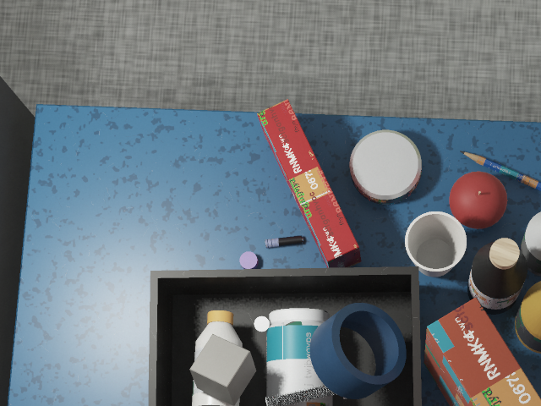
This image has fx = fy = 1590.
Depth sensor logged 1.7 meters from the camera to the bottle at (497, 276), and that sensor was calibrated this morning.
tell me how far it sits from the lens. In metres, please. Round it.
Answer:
1.7 meters
